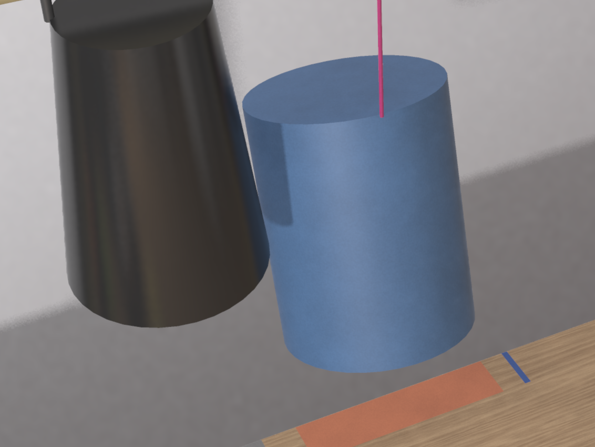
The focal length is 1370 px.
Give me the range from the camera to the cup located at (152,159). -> 42.8 cm
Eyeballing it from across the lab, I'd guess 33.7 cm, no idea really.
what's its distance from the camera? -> 42.8 cm
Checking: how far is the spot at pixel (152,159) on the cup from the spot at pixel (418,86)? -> 12.9 cm
